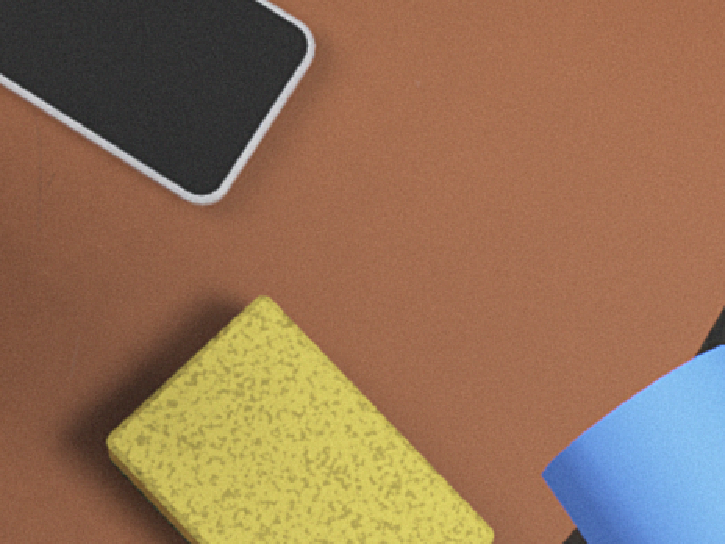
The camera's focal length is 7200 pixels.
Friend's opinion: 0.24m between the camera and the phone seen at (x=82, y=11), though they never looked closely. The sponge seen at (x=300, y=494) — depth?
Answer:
~2.32m
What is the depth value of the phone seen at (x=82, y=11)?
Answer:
~2.37m
